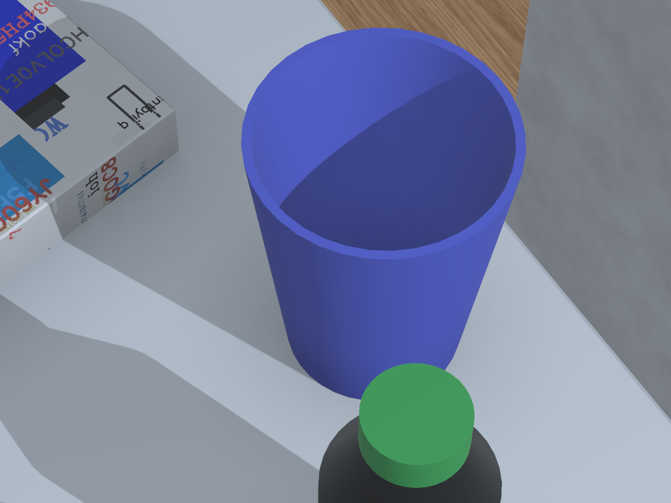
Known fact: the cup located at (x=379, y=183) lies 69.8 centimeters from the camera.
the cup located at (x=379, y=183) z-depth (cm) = 69.8
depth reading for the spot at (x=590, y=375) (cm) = 70.5
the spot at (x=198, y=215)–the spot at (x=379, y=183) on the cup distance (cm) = 7.5
